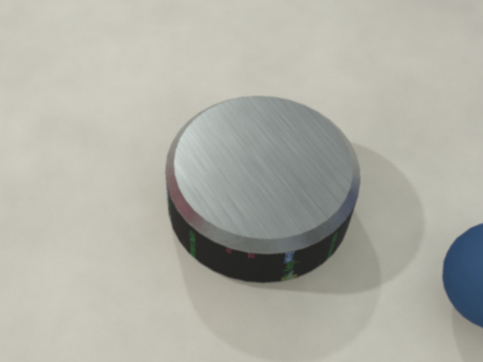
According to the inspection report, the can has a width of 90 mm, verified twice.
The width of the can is 90 mm.
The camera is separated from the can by 322 mm.
